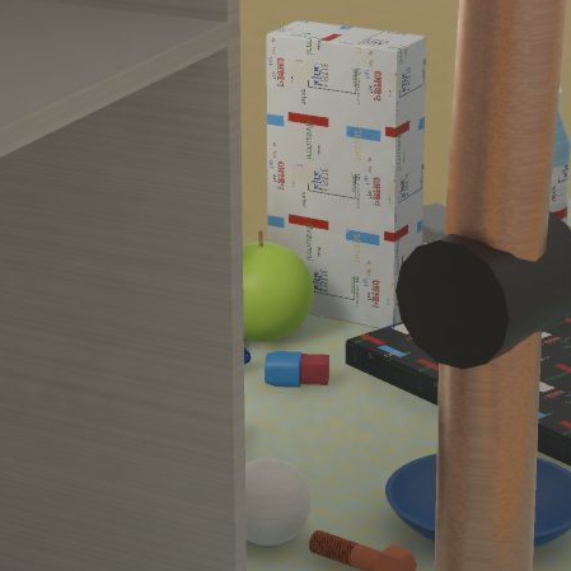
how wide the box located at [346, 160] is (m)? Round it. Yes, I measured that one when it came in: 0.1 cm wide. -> It looks closer to 0.1m, so I'd double-check that 0.1 cm.
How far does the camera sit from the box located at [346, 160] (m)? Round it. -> That's 1.3m.
